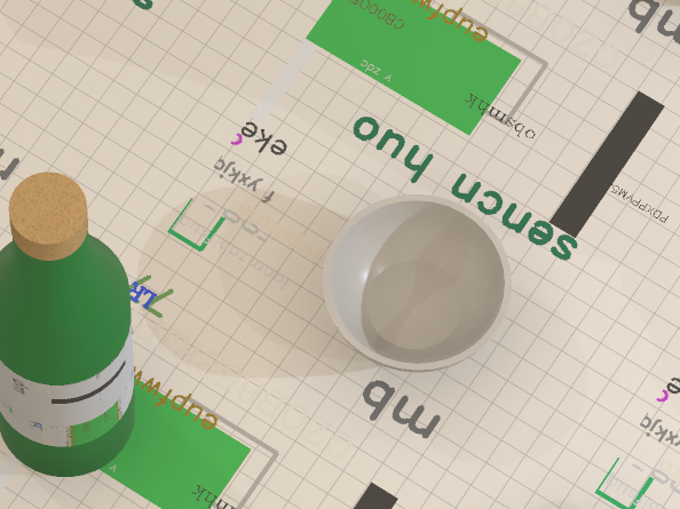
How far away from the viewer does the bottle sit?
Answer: 1.73 metres
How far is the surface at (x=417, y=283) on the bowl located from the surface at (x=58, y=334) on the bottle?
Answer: 0.23 metres
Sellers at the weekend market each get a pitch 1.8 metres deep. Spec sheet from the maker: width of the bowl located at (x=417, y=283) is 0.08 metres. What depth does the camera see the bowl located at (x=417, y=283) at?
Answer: 1.89 metres
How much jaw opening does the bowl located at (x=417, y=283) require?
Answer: 0.08 metres
